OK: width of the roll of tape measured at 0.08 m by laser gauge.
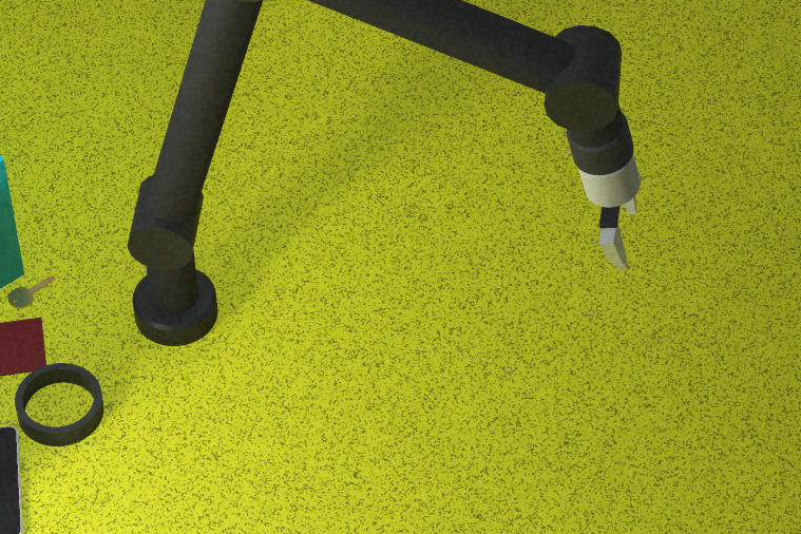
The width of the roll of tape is 0.08 m.
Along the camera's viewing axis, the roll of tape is 2.53 m out.
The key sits 2.61 m from the camera.
